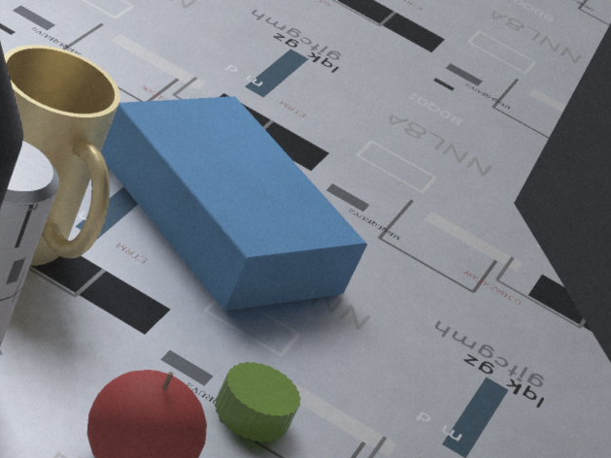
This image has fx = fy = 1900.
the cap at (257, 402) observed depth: 101 cm
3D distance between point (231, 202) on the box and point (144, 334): 11 cm
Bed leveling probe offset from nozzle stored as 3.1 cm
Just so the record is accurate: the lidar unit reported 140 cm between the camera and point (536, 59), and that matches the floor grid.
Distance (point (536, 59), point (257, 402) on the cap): 55 cm
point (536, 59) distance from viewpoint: 140 cm
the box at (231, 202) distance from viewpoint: 102 cm
